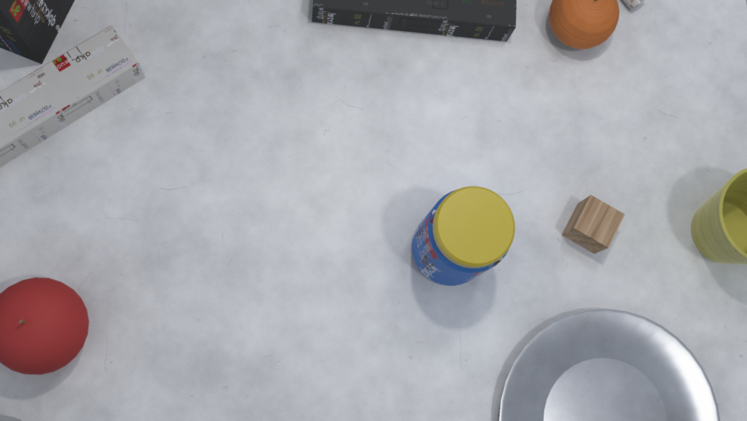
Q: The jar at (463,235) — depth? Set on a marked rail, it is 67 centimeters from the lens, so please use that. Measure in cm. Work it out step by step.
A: Distance from the camera = 67.0 cm (your figure)
No estimate is needed, so the answer is 67.0 cm.
